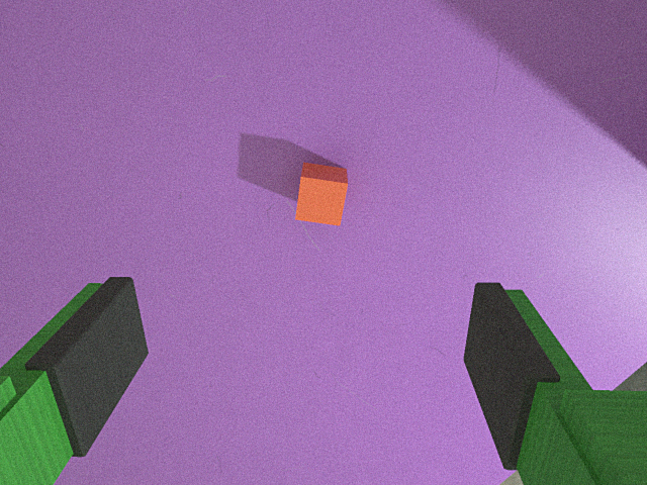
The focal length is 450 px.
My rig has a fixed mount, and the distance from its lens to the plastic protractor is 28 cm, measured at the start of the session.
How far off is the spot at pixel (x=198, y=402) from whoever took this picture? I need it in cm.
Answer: Maybe 34 cm.
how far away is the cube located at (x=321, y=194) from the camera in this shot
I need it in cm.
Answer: Looks like 23.3 cm.
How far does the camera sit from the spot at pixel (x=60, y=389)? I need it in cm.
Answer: Around 8.8 cm.
